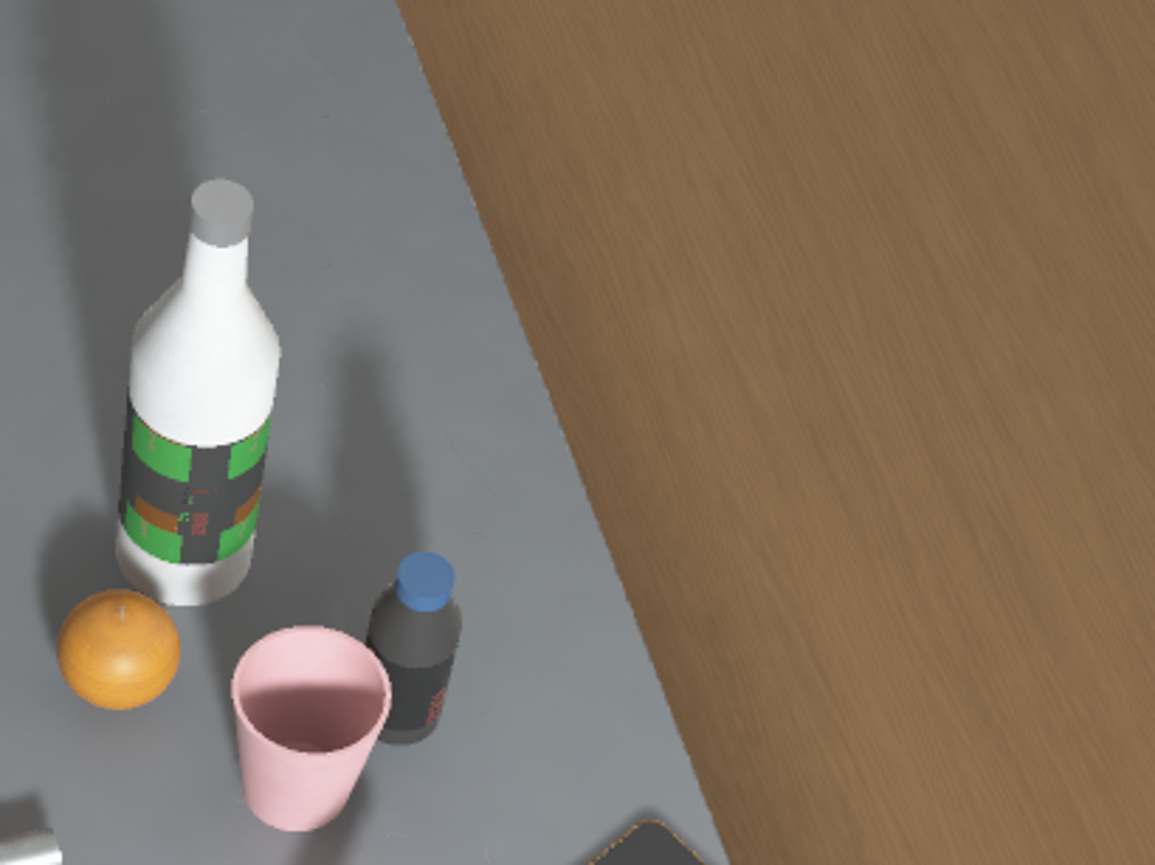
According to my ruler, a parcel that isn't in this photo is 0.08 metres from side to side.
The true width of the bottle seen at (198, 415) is 0.07 metres.
